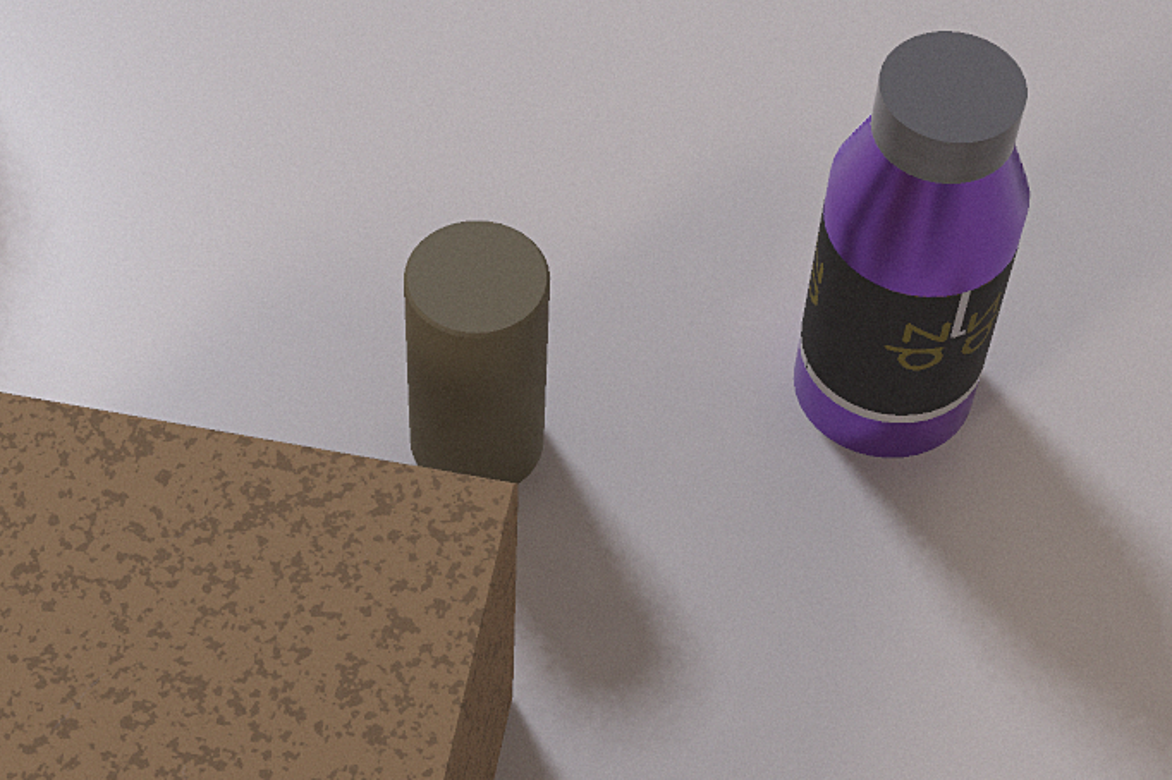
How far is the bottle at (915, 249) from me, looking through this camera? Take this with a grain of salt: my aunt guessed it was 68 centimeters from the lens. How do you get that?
Real size ~ 4.2 cm
Edge pixels: (819, 219), (1011, 267)
Size in pixels = sqrt((1011 - 819)**2 + (267 - 219)**2) = 198 px
Focal length ~ 2520 px
Distance from the camera = focal length * real size / size in pixels = 2520 * 4.2 / 198 = 53.5 cm
